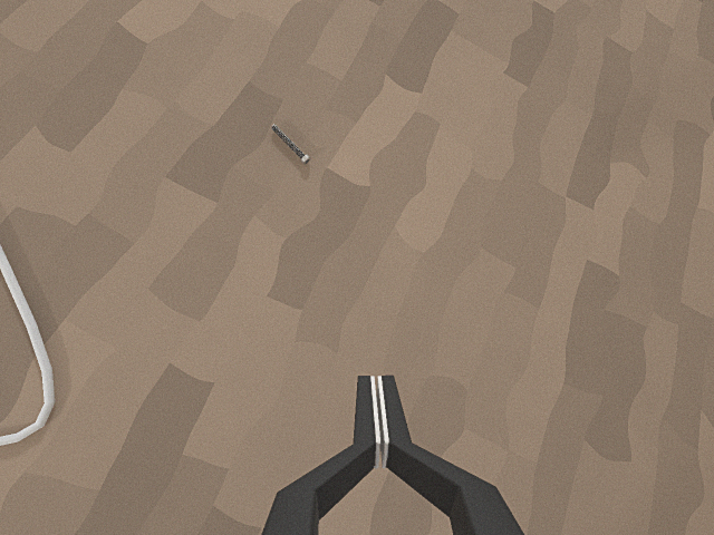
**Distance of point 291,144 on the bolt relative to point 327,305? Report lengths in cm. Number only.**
10.5

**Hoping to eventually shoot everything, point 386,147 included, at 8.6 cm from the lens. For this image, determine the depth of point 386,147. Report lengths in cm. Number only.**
24

